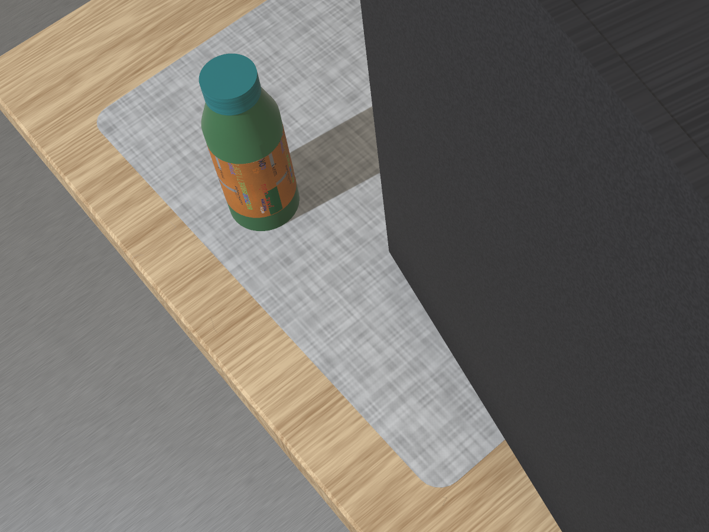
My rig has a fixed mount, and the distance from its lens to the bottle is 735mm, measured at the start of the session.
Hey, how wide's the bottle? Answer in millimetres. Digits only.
55

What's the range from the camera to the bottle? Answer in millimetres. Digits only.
735

